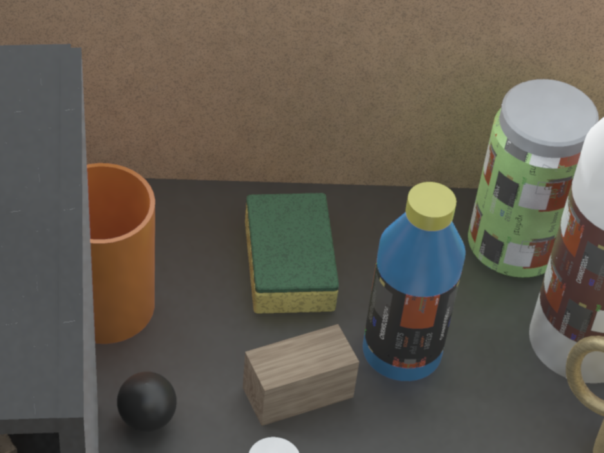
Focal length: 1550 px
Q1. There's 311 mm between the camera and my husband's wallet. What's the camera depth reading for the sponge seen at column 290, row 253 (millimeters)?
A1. 1104 mm

